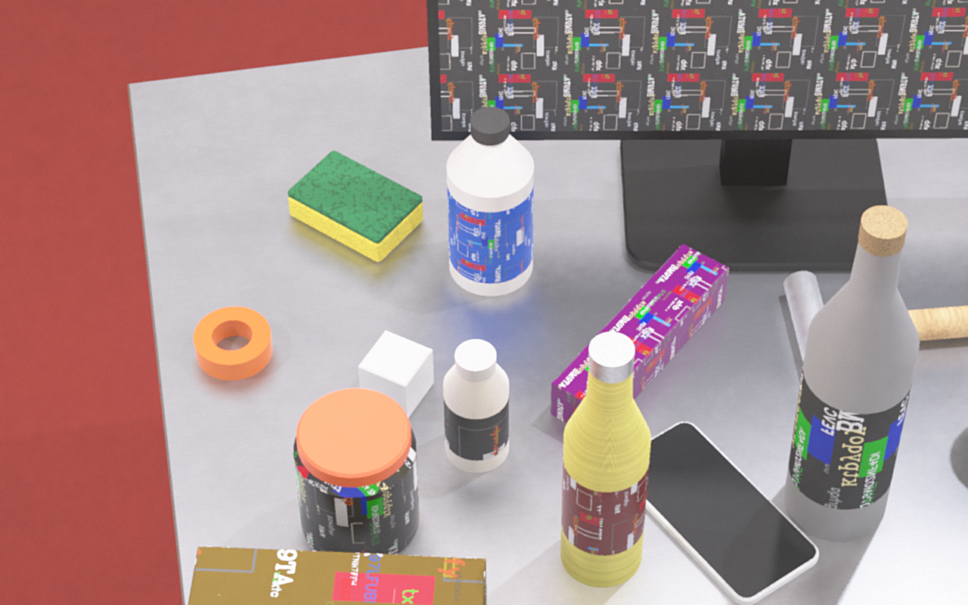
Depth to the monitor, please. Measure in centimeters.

183 cm

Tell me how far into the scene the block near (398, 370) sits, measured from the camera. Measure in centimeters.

173 cm

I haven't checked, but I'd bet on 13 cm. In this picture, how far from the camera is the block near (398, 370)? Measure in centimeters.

173 cm

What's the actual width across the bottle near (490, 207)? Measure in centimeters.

7 cm

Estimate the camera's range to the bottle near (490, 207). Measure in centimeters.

176 cm

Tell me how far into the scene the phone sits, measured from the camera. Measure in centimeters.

168 cm

